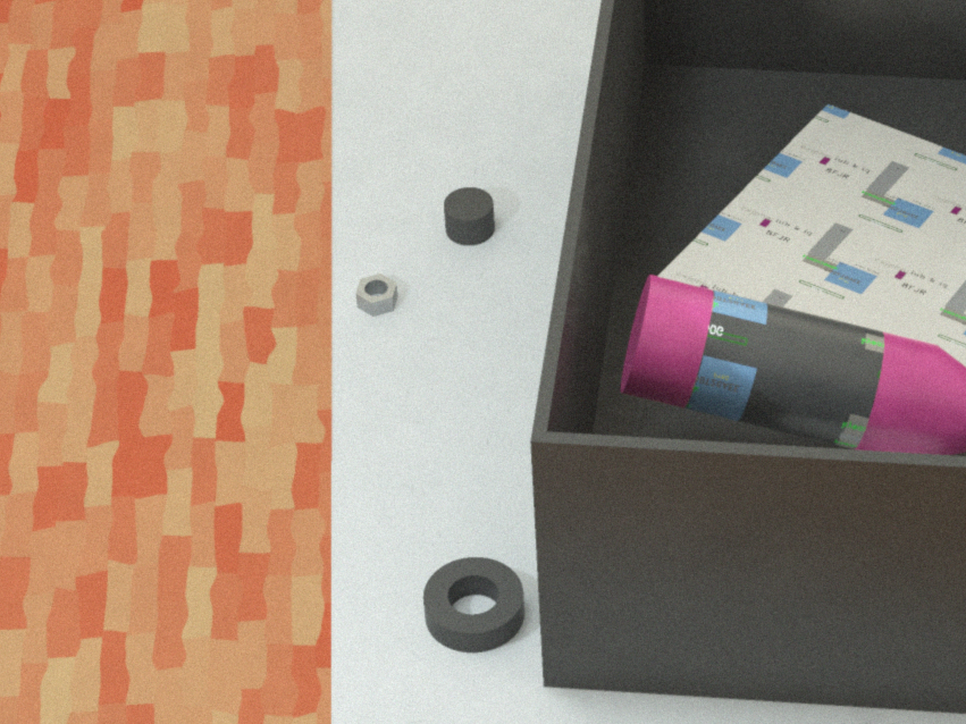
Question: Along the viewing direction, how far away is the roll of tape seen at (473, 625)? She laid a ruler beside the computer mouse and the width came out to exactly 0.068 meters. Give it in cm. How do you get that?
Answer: Actual size ≈ 6.2 cm
Edges: (423, 604), (523, 604)
Size in the image = 523 - 423 = 100 px
Focal length ≈ 3270 px
Depth = focal length * actual size / size in the image = 3270 * 6.2 / 100 = 202.7 cm
